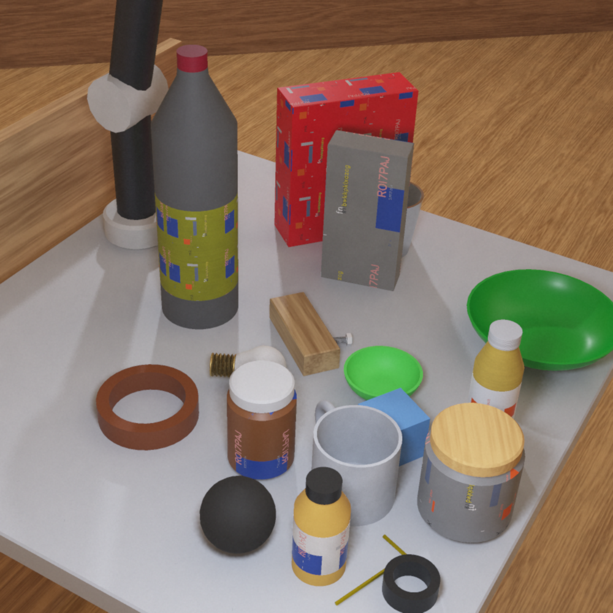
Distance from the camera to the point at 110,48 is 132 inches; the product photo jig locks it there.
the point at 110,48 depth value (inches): 132
